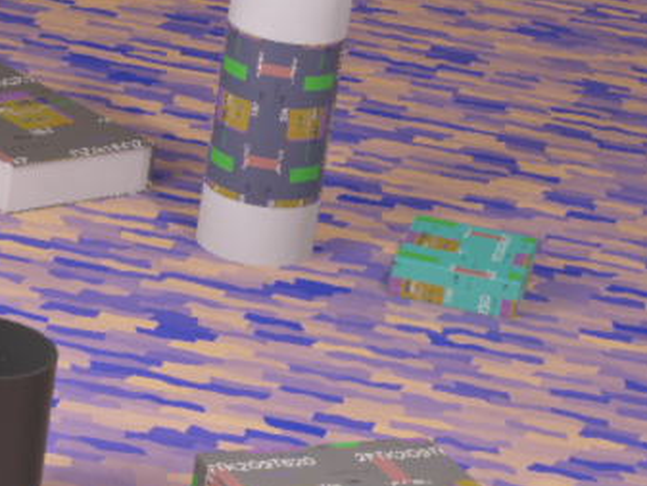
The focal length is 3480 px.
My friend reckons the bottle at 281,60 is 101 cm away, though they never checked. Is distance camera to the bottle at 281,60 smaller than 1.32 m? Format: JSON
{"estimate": false}
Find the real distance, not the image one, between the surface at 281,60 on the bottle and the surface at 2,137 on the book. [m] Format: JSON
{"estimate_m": 0.21}
